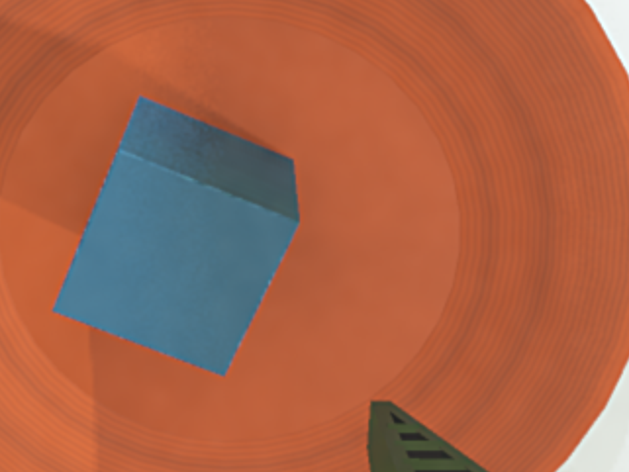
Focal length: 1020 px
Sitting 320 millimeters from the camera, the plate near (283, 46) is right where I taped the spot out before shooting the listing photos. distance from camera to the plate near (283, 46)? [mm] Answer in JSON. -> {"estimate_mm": 320}
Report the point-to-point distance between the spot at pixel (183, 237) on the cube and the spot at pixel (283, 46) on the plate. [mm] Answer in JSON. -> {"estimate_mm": 75}
